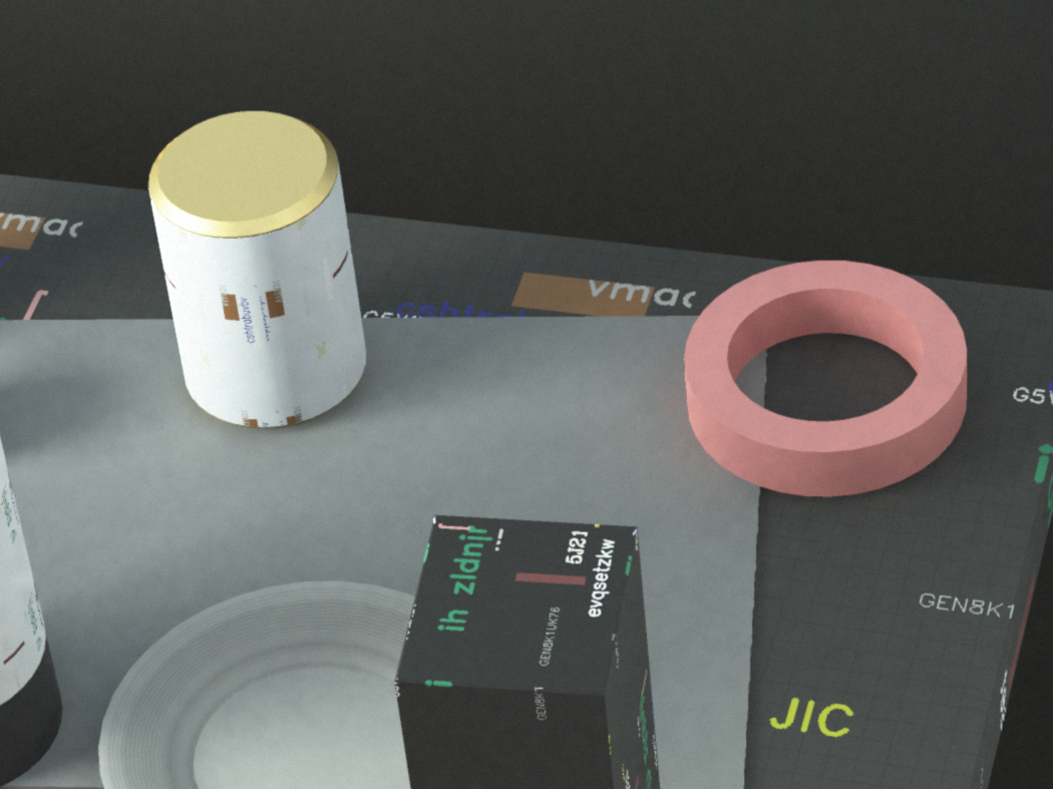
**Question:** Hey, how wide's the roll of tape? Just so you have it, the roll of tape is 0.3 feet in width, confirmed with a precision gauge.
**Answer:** 0.3 feet

